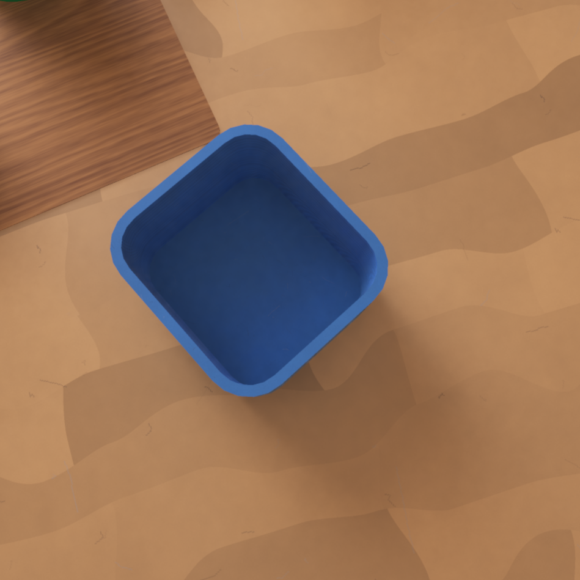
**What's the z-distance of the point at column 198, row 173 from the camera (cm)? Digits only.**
34.7

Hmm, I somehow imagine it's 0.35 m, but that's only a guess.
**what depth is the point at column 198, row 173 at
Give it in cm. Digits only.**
34.7

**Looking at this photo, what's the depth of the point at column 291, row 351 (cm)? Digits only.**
38.6

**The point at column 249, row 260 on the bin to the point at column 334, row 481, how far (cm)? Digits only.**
15.9

